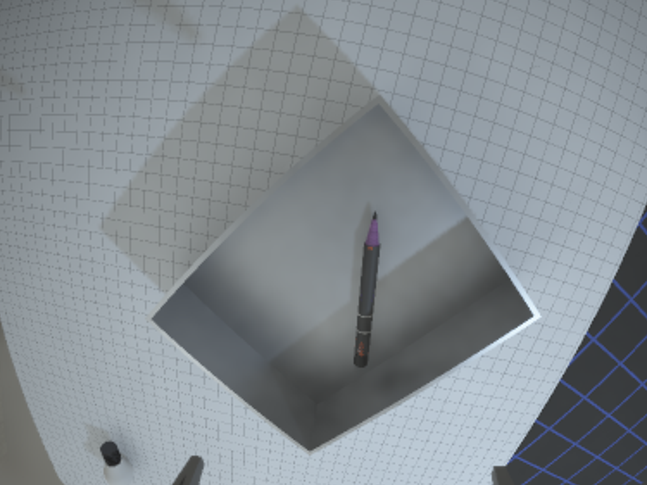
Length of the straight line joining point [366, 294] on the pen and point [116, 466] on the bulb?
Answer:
around 0.277 m
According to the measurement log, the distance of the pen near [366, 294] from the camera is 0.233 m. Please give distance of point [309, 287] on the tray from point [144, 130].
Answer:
around 0.139 m
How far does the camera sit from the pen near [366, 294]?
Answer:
0.233 m
